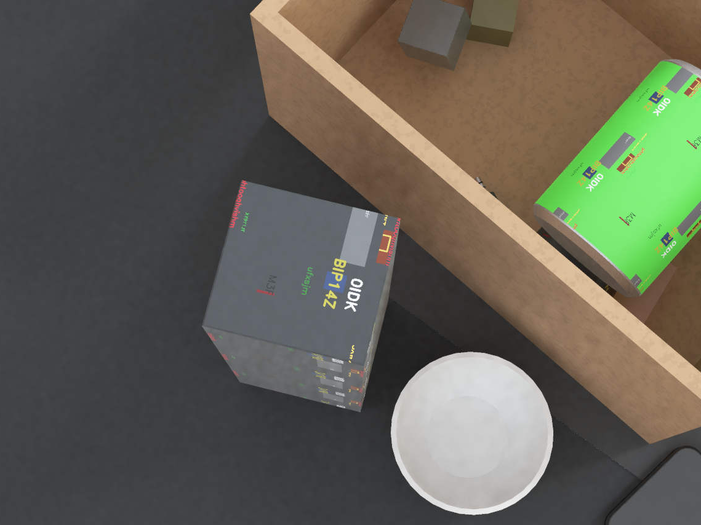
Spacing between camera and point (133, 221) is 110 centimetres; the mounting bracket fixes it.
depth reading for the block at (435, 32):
105.4 centimetres.
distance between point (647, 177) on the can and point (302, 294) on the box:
26.1 centimetres.
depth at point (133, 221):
110 centimetres.
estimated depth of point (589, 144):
96.6 centimetres.
